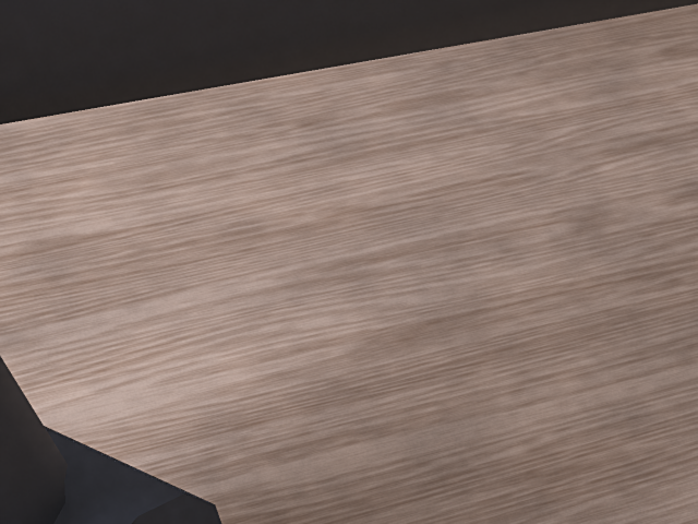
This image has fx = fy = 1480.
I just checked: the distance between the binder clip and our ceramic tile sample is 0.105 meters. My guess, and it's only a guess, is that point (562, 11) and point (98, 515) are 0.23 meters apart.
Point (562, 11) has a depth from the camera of 0.358 meters.
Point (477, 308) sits 0.68 meters from the camera.
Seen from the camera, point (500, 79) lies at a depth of 0.843 meters.
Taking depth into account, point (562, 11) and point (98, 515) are 0.174 meters apart.
